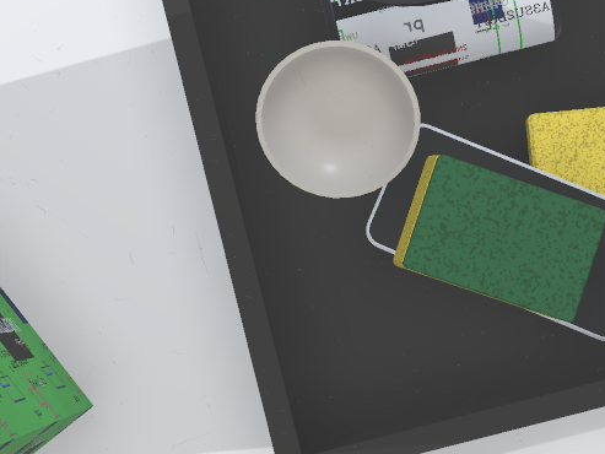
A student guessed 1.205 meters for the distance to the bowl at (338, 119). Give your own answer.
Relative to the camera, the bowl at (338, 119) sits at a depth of 1.092 meters.
